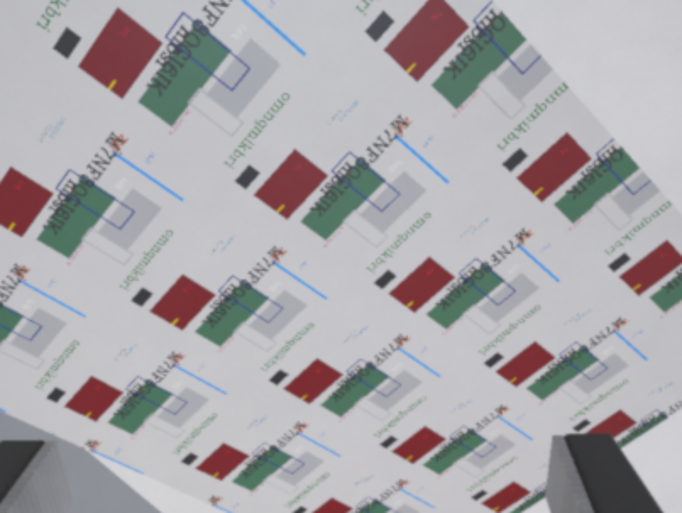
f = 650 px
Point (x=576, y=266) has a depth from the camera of 0.21 meters.
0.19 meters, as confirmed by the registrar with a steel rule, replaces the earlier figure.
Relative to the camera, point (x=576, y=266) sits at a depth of 0.19 meters.
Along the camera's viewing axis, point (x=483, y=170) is 0.17 meters out.
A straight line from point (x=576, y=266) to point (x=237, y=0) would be 0.12 meters long.
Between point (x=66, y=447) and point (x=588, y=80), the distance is 0.2 meters.
